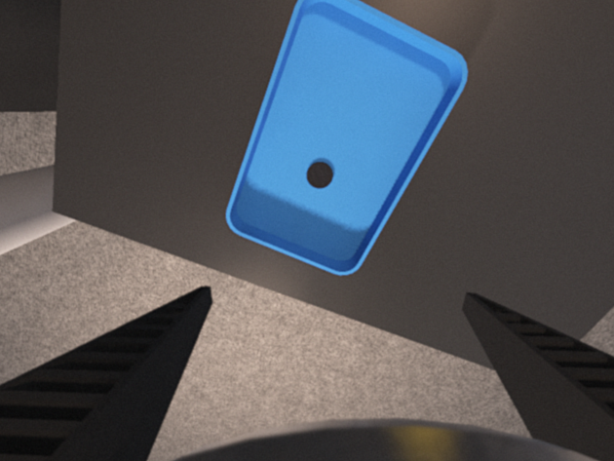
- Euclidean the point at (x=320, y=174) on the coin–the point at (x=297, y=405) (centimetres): 184
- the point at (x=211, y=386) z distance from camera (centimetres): 172
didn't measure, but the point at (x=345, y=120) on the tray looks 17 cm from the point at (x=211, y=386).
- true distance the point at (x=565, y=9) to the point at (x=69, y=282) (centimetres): 193
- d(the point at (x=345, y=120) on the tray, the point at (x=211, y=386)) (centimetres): 188
